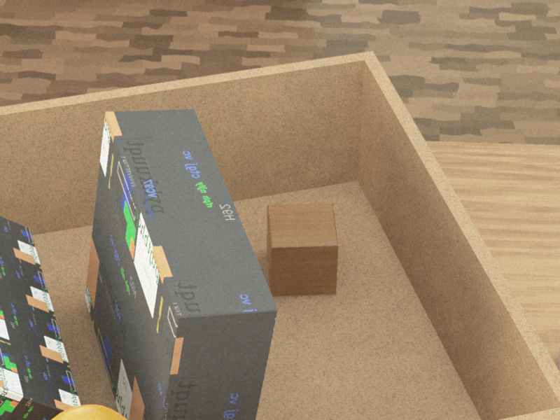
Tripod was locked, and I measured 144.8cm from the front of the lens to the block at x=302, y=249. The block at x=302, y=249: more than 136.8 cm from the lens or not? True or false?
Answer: True.
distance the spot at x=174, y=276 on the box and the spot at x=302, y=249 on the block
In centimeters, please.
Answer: 26.6 cm.
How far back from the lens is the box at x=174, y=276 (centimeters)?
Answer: 119.9 cm.
